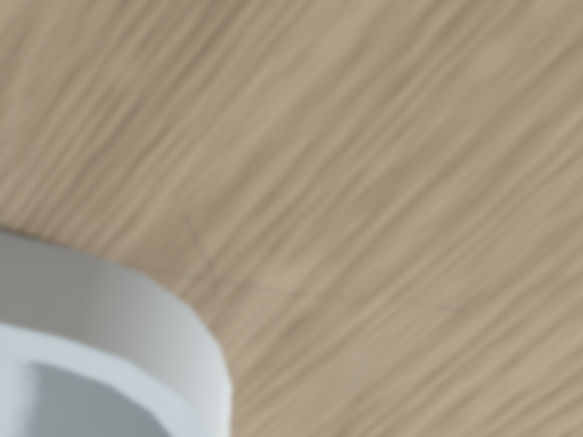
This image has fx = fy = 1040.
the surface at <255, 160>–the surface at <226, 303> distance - 33 millimetres
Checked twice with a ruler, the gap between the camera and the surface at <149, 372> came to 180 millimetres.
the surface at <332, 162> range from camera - 185 millimetres
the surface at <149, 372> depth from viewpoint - 180 millimetres
